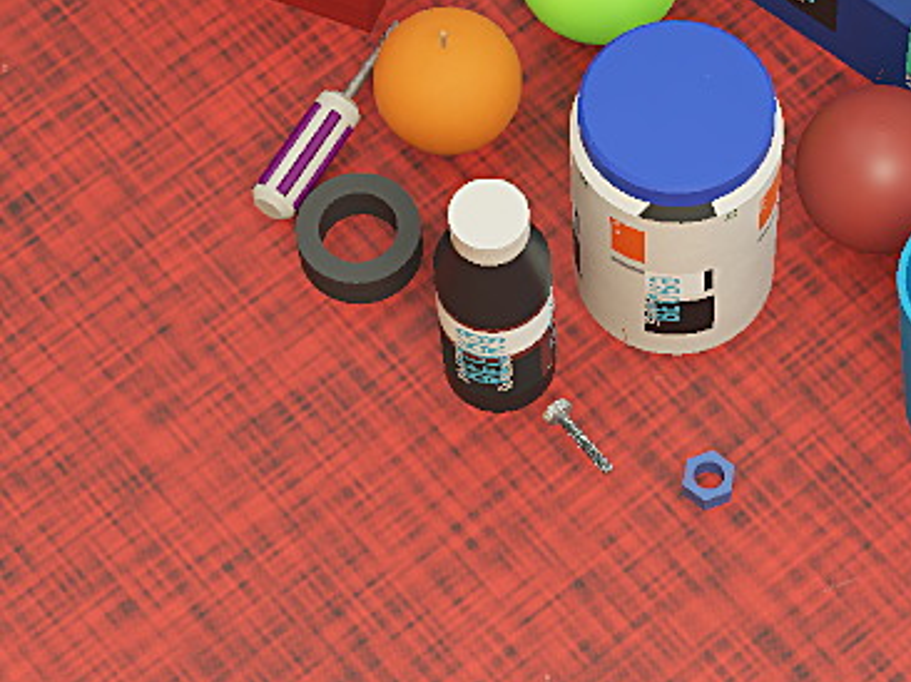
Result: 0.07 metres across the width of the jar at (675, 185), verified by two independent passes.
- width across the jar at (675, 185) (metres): 0.07
